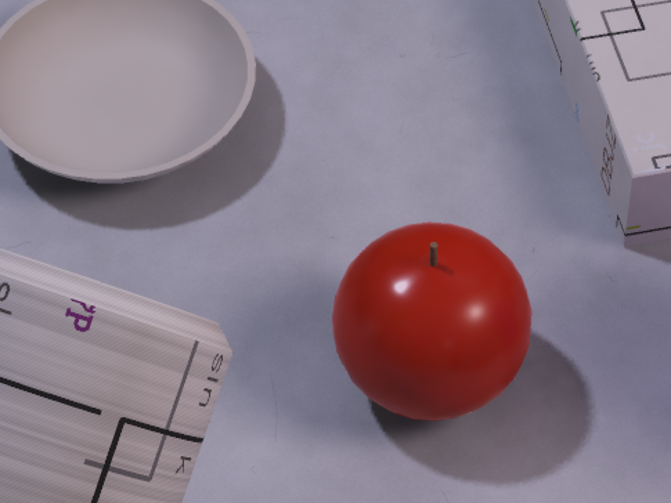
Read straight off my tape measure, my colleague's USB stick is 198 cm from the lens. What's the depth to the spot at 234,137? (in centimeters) 88.5 cm
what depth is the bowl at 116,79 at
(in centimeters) 90 cm
